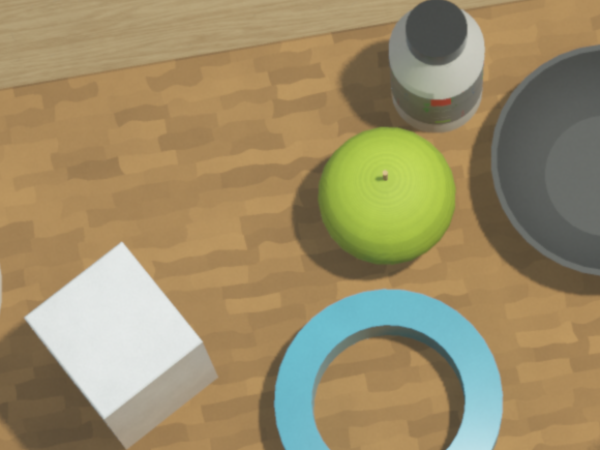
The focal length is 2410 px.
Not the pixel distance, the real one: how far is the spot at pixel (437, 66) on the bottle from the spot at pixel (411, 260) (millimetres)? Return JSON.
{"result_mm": 100}
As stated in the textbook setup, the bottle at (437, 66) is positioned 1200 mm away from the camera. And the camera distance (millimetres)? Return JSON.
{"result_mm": 1200}
